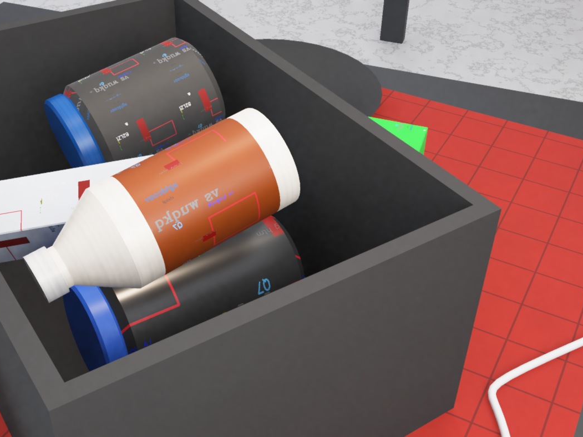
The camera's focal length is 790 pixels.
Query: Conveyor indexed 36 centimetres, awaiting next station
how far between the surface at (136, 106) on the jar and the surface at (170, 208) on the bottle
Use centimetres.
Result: 14.3
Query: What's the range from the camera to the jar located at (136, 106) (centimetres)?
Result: 56.2
